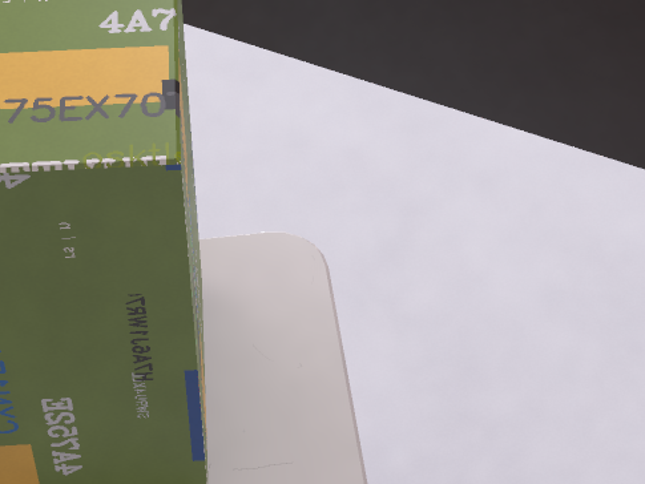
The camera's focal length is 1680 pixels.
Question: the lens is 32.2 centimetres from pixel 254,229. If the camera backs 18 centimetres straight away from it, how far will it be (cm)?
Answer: 50.2 centimetres

